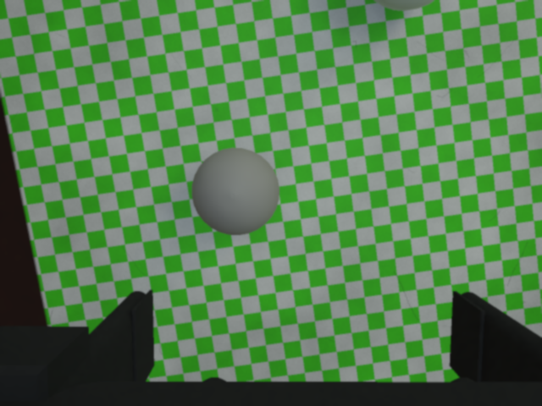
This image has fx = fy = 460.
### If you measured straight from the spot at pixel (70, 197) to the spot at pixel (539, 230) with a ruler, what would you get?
302 millimeters

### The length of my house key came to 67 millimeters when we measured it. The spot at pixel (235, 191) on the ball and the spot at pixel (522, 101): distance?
191 millimeters

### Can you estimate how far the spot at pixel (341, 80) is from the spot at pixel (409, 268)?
128 millimeters

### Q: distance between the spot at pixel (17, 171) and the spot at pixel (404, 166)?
246 millimeters

